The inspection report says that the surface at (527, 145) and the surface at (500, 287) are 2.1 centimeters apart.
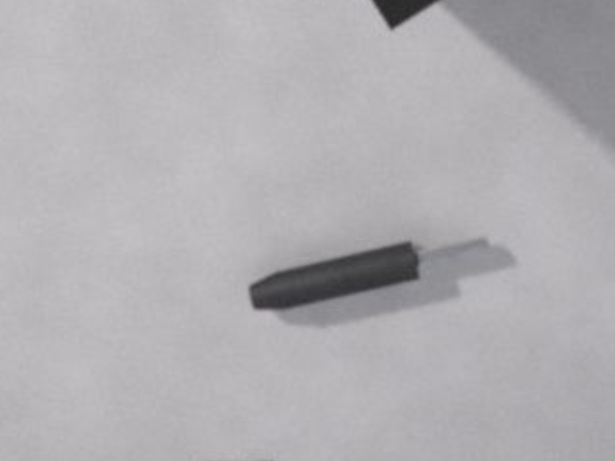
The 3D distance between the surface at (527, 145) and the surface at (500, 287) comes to 2.1 centimeters.
